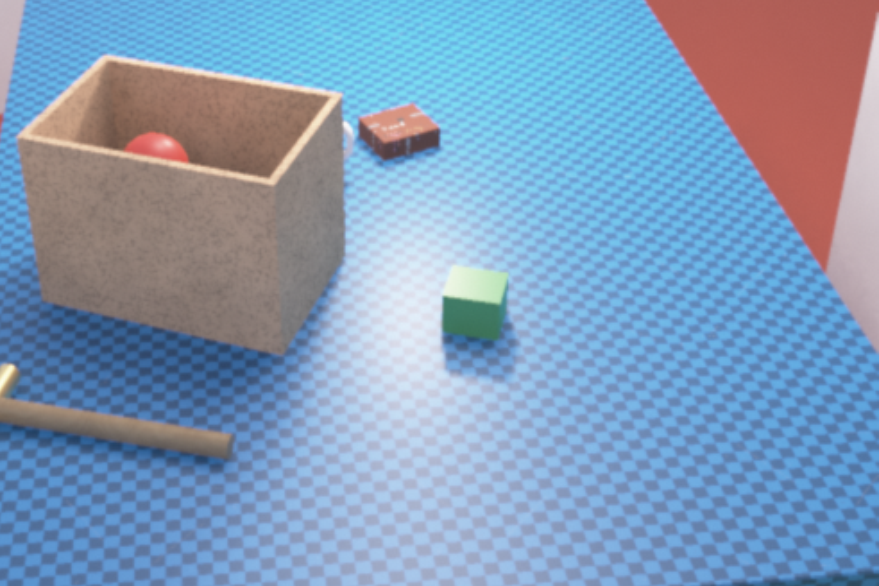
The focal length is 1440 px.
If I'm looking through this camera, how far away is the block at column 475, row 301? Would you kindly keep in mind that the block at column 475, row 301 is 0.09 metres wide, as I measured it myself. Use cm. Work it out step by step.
Real size = 9.0 cm (as stated)
Edges: (442, 298), (506, 307)
Size in the image = sqrt((506 - 442)^2 + (307 - 298)^2) = 65 px
Depth = focal length * real size / size in the image = 1440 * 9.0 / 65 = 199.4 cm
